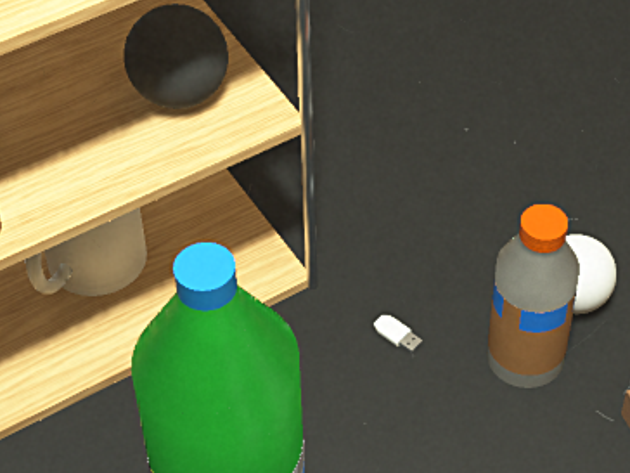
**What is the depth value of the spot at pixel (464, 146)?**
124cm.

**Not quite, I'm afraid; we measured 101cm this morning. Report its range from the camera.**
101cm.

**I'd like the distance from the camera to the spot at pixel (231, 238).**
96cm.

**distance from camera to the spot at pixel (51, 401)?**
88cm.

